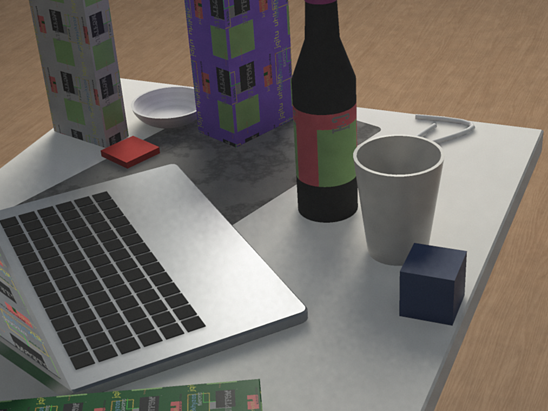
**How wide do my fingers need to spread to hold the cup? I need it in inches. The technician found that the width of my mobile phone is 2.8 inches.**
2.7

